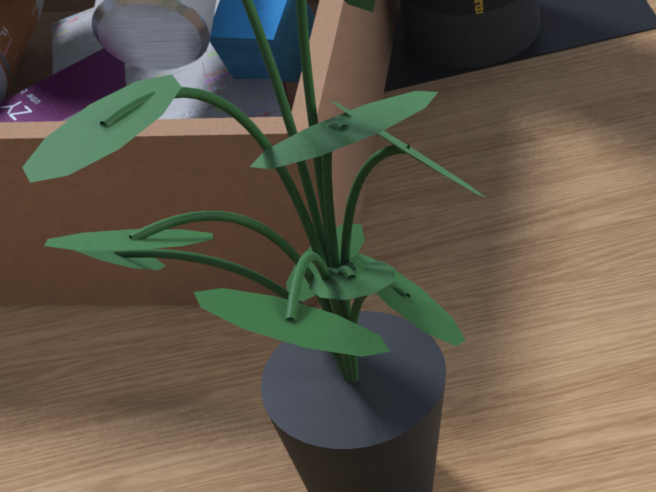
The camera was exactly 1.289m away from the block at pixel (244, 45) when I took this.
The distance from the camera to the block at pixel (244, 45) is 1.289m.
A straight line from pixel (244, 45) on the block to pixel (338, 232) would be 0.318m long.
